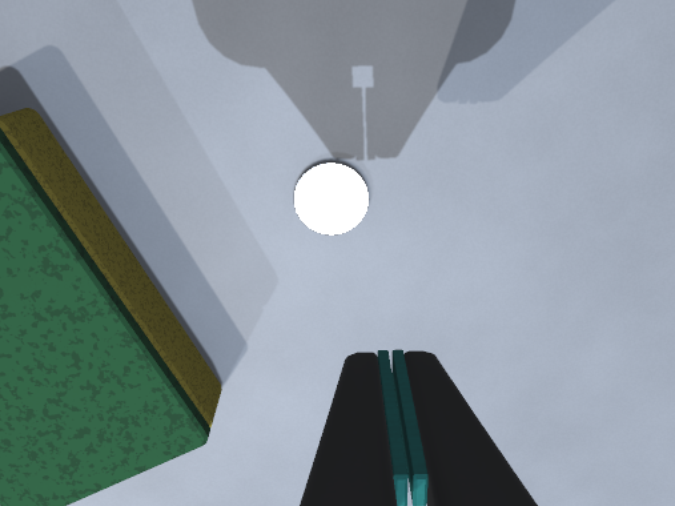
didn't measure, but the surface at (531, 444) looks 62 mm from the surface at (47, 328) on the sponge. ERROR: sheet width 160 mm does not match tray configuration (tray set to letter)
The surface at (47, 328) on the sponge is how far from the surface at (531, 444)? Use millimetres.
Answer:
The distance from the surface at (47, 328) on the sponge to the surface at (531, 444) is 166 mm.
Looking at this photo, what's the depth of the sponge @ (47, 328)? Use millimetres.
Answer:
Seen from the camera, the sponge @ (47, 328) lies at a depth of 168 mm.
